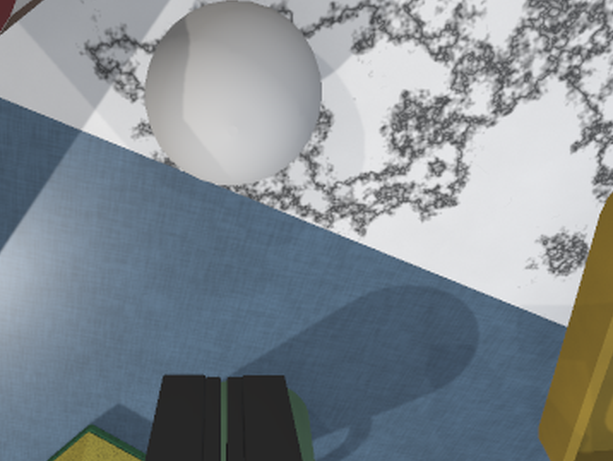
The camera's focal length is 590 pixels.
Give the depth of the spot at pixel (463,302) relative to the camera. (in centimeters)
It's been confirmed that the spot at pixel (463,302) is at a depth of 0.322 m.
32.2 cm

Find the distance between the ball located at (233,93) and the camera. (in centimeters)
18.7 cm

